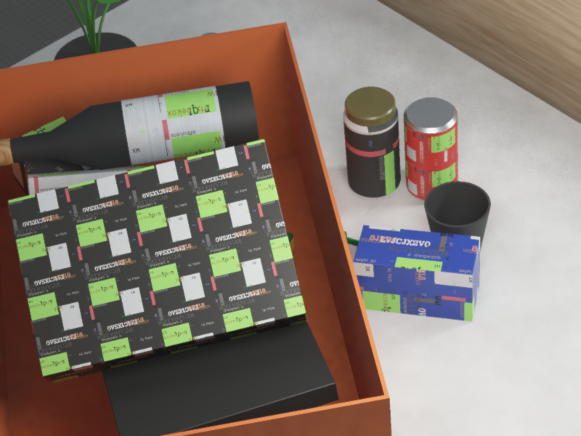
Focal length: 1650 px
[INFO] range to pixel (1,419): 6 ft.
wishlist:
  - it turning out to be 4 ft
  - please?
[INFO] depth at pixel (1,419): 6 ft.
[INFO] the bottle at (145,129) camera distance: 6 ft.
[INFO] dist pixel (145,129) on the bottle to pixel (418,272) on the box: 1 ft.
